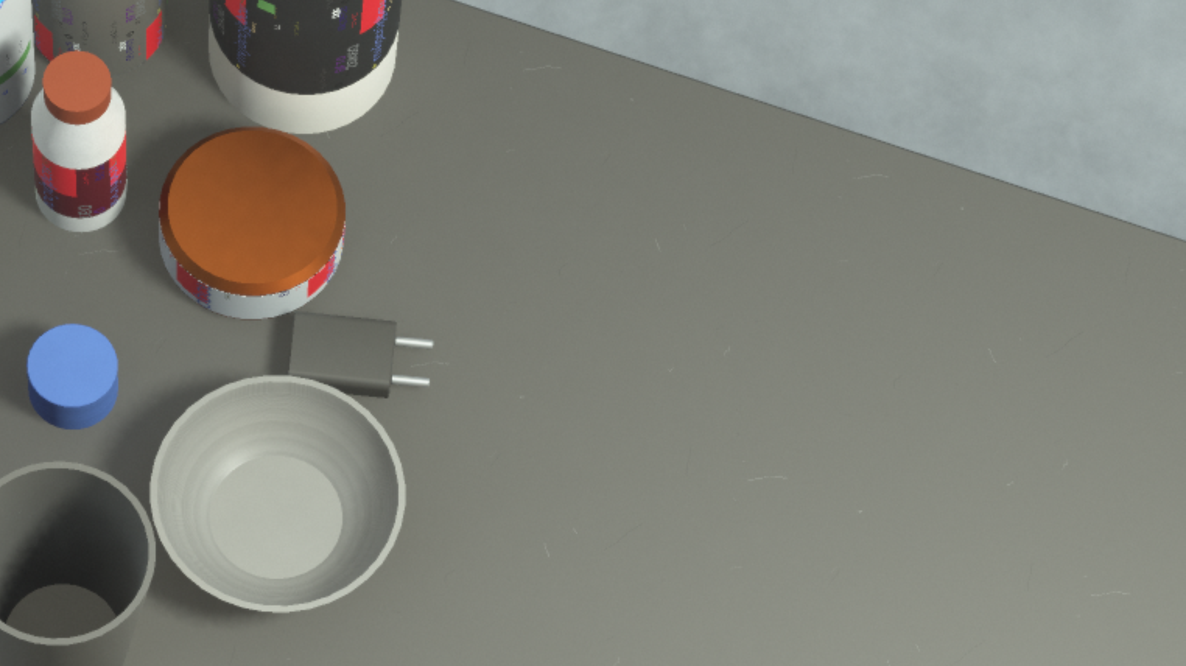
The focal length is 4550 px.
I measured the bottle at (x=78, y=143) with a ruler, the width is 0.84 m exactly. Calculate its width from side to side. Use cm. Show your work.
0.84 m can't be right, so I'll go by the picture.
Depth: about 202.5 cm
Edges: (33, 141), (125, 141)
Apparent size = 125 - 33 = 92 px
Actual size = depth * apparent size / focal length = 202.5 * 92 / 4550 = 4.1 cm
